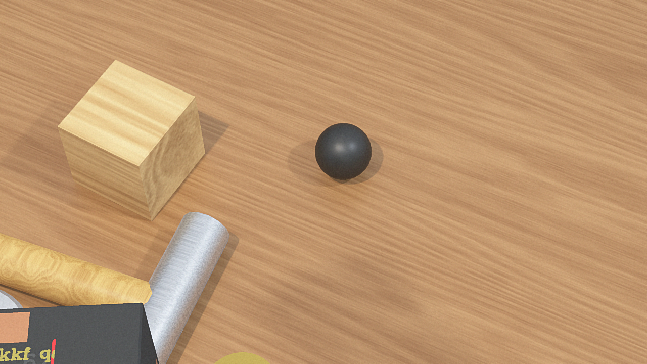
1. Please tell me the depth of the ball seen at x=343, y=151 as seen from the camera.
approx. 81.1cm
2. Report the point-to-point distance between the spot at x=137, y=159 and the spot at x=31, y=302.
approx. 9.5cm
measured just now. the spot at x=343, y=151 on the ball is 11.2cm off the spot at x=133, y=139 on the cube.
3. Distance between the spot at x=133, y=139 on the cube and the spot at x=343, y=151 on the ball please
11.2cm
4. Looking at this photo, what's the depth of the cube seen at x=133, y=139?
approx. 79.4cm
